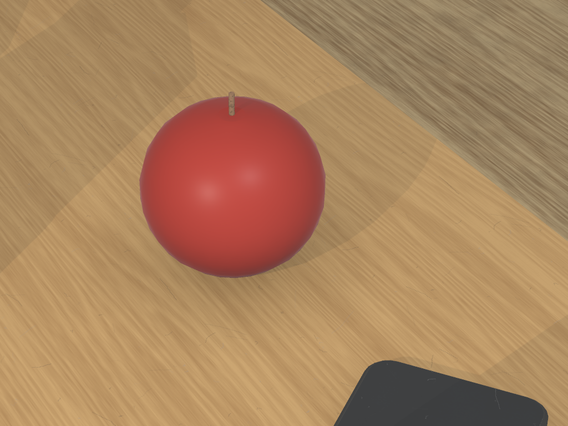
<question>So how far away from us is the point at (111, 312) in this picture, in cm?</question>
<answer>Approx. 66.1 cm</answer>
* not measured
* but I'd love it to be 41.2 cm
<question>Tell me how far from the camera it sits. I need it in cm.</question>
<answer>Approx. 66.1 cm</answer>
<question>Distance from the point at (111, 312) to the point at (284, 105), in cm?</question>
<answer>Approx. 18.1 cm</answer>
